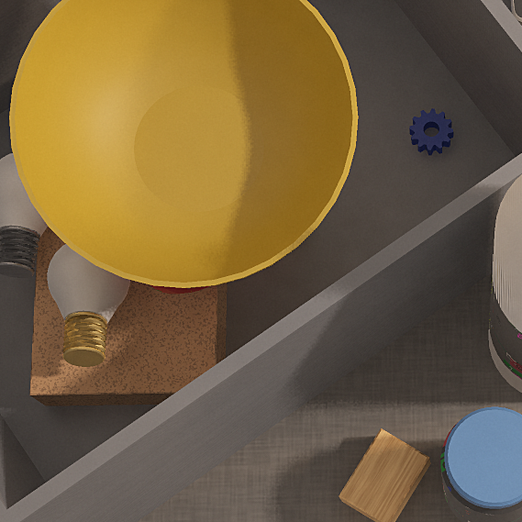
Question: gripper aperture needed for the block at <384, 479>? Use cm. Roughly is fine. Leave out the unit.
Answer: 4

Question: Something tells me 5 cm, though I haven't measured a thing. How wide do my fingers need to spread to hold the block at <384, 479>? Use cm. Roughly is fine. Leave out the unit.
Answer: 4

